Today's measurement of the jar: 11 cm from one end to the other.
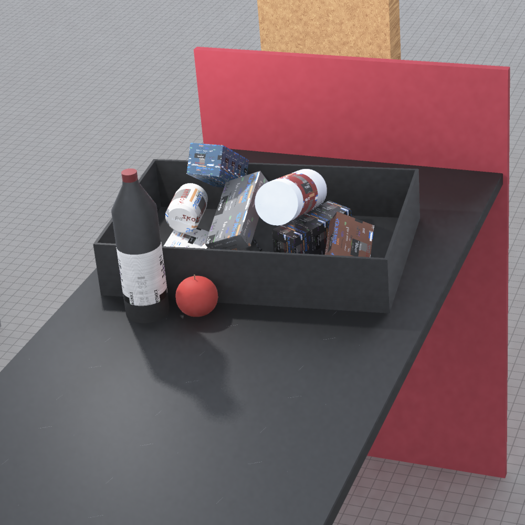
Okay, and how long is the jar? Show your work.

Actual span ≈ 11.0 cm (given)
So the length is 11.0 cm.
